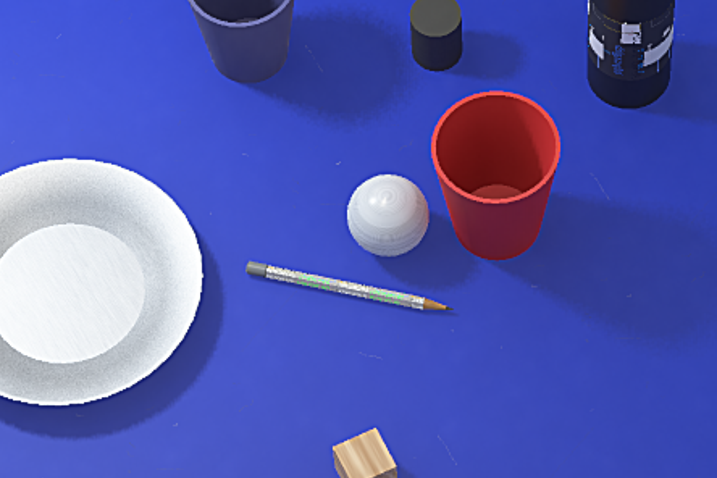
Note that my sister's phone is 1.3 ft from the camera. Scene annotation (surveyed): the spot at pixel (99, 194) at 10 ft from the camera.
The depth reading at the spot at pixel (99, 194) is 10 ft.
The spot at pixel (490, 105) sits 9.7 ft from the camera.
